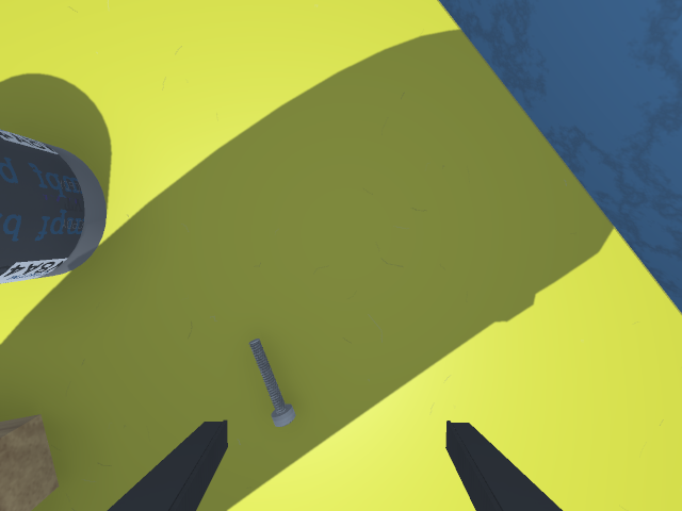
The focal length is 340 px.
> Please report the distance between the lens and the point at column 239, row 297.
7in.
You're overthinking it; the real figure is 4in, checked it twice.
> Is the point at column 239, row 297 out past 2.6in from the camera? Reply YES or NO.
YES.
